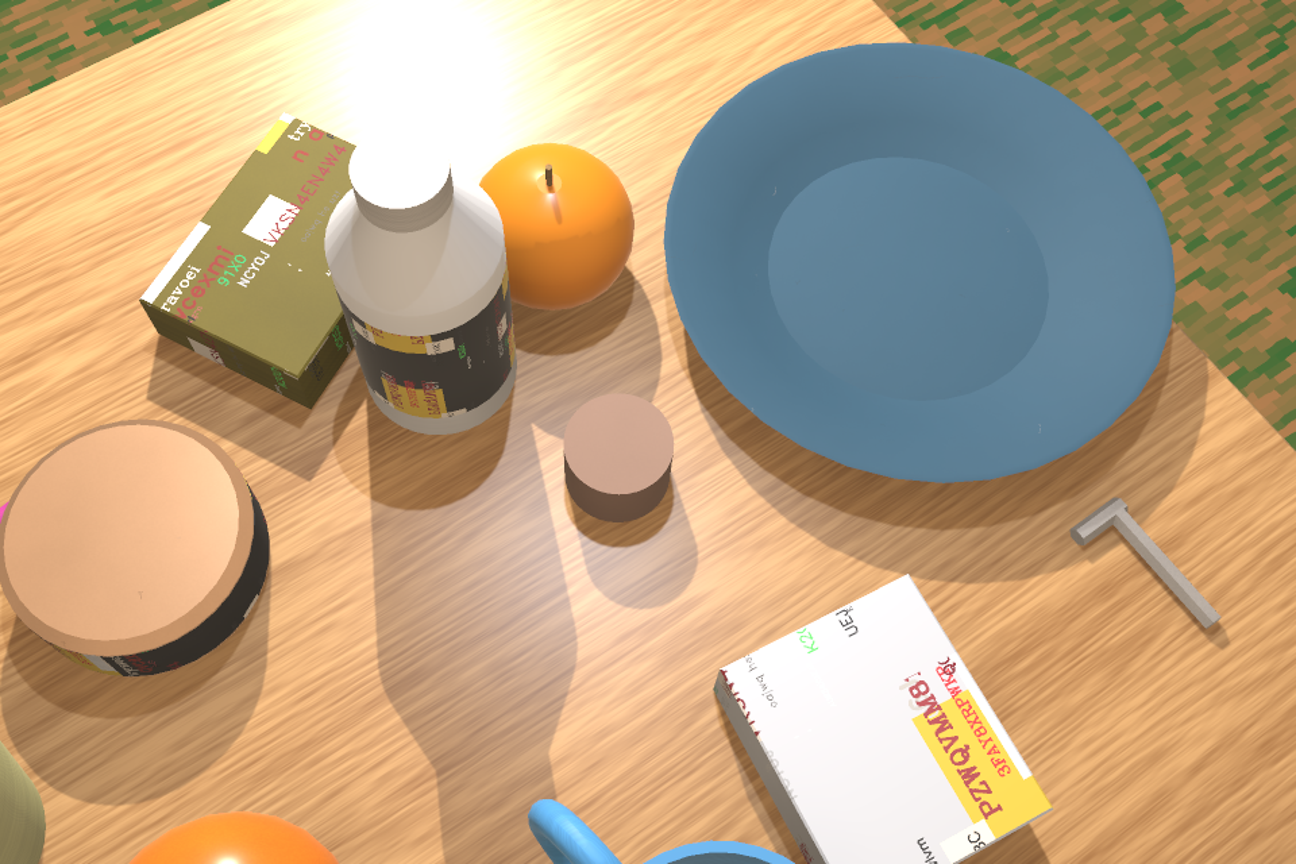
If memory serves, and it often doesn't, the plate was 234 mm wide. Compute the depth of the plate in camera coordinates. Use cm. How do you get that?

True size ≈ 19.6 cm
Opposite edges: (674, 180), (1164, 344)
Size in the image = √((1164 - 674)² + (344 - 180)²) = 517 px
Focal length ≈ 1390 px
Depth = focal length · true size / size in the image = 1390 · 19.6 / 517 = 52.7 cm
